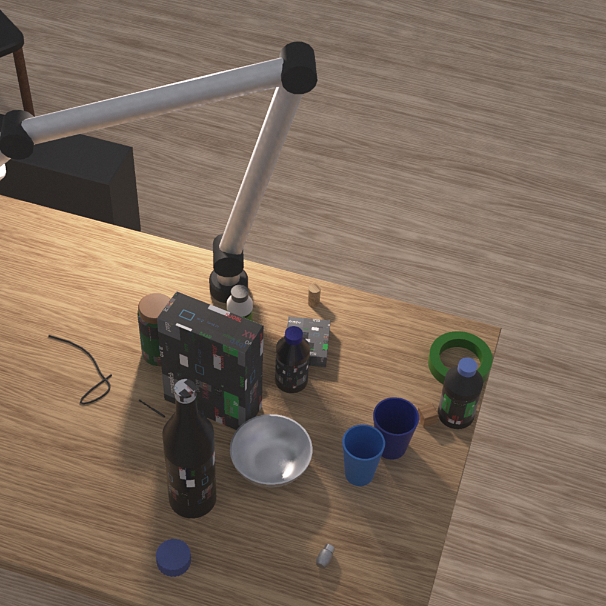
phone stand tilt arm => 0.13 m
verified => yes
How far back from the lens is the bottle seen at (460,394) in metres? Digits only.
1.88
